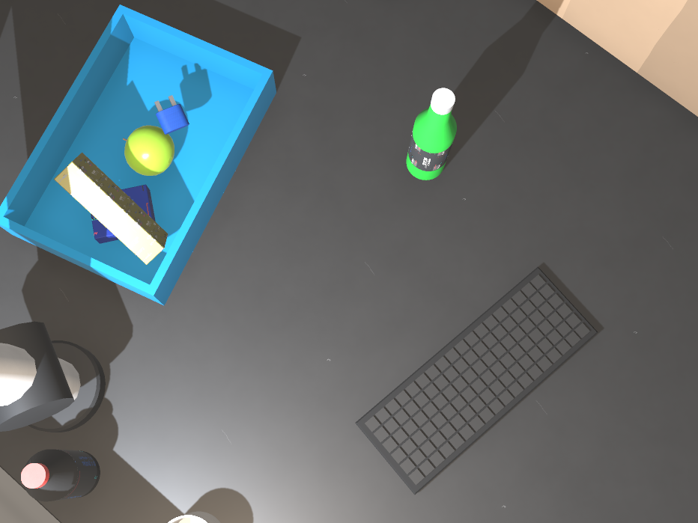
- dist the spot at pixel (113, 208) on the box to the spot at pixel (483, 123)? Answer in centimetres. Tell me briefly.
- Estimated: 58.1 centimetres.
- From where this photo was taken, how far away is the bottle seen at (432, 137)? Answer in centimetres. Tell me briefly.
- Approximately 113.9 centimetres.
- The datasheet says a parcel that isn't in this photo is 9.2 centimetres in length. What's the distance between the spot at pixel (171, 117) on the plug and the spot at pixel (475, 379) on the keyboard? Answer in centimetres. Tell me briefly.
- Straight line: 58.6 centimetres.
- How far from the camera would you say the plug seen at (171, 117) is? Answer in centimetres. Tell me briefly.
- Somewhere near 122.1 centimetres.
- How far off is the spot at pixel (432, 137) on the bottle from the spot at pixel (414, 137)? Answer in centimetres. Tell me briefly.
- Estimated: 4 centimetres.
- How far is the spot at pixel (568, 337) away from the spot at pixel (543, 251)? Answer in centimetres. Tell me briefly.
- About 13.8 centimetres.
